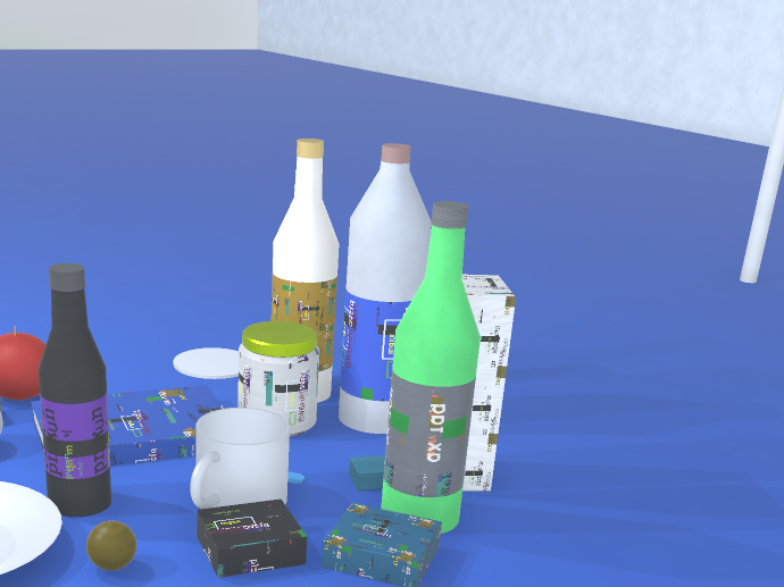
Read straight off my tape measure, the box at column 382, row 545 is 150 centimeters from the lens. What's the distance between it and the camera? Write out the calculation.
Distance from the camera = 150.0 cm (given)
So the depth is 150.0 cm.
